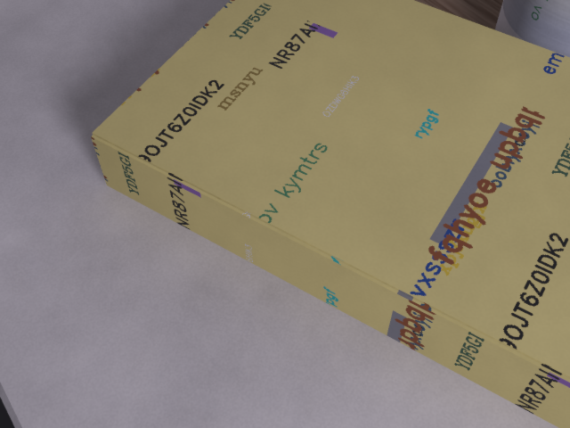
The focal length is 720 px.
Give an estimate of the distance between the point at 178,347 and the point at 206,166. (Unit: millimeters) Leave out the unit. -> 58
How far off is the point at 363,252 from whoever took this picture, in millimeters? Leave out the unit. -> 212
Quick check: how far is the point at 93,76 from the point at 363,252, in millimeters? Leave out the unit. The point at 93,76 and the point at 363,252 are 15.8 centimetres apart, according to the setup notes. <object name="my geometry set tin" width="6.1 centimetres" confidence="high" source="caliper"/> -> 158
